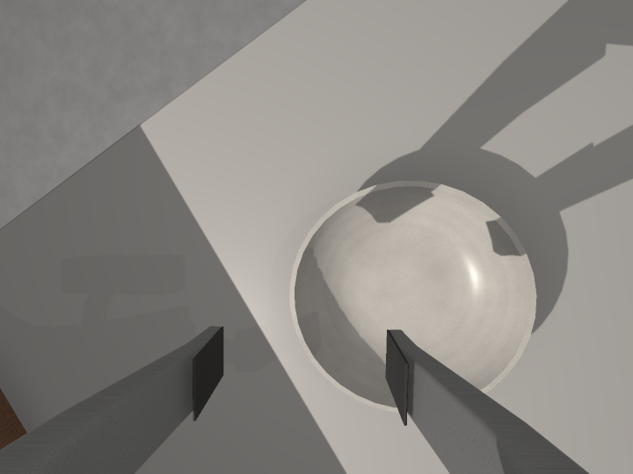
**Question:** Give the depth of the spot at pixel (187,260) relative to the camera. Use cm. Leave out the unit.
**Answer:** 26

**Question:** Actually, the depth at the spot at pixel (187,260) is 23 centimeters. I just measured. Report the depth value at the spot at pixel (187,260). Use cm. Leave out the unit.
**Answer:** 23

